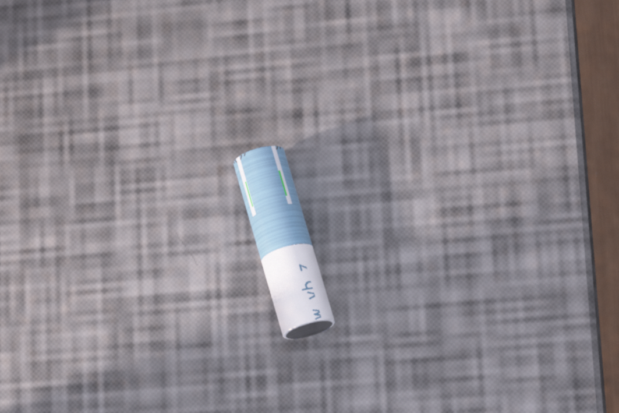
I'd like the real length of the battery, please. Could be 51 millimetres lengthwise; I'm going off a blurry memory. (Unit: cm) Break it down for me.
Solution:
Depth ≈ 83.9 cm
Opposite edges: (257, 148), (310, 335)
Apparent size = √((310 − 257)² + (335 − 148)²) = 194 px
Focal length ≈ 2450 px
Physical size = depth × apparent size / focal length = 83.9 × 194 / 2450 = 6.6 cm
